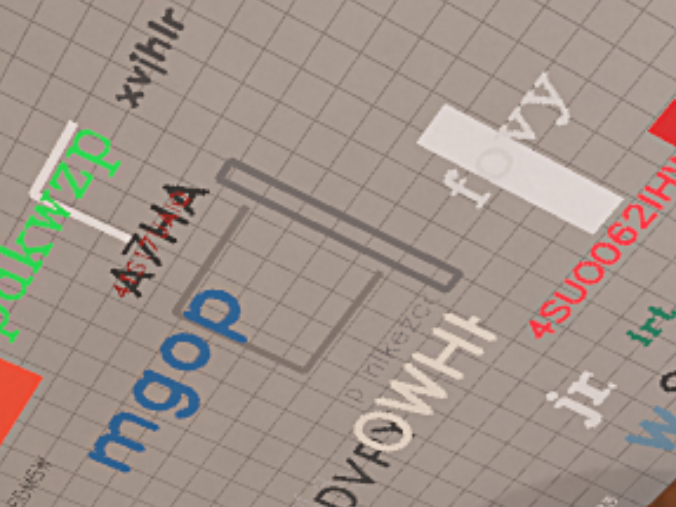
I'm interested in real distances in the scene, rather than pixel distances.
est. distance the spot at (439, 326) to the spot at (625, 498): 8cm
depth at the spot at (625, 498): 41.2cm
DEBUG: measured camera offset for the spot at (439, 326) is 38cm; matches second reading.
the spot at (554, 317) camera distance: 38.1cm
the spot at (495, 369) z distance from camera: 38.9cm
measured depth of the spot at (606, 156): 35.6cm
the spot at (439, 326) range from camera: 38cm
